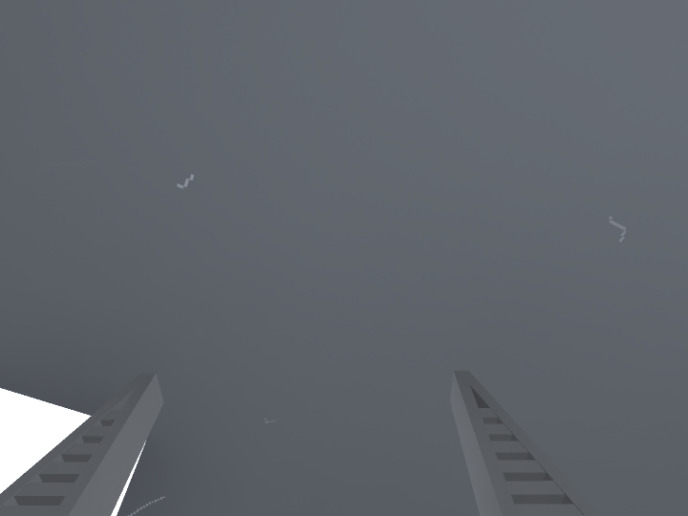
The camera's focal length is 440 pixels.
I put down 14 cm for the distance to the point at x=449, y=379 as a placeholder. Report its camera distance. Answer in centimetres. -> 11.6
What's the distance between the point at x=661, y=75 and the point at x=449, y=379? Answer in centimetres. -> 8
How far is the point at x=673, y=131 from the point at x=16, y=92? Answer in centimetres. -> 12.6
